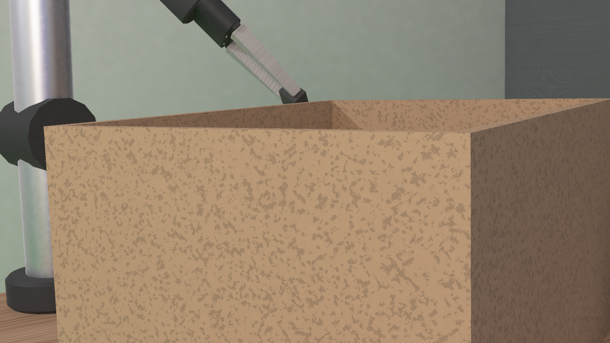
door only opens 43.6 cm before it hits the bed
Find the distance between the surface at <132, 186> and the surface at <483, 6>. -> 409.5 cm or so.
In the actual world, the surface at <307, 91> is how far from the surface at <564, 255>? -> approx 325.7 cm
